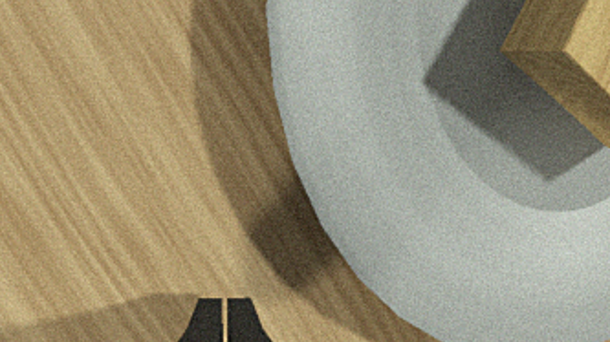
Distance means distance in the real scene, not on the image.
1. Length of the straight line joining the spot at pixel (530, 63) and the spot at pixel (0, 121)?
About 14.9 cm.
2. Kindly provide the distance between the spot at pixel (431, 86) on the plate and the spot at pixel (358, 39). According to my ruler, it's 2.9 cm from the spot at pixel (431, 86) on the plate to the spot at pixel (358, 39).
2.9 cm
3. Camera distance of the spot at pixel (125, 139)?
14.1 cm.
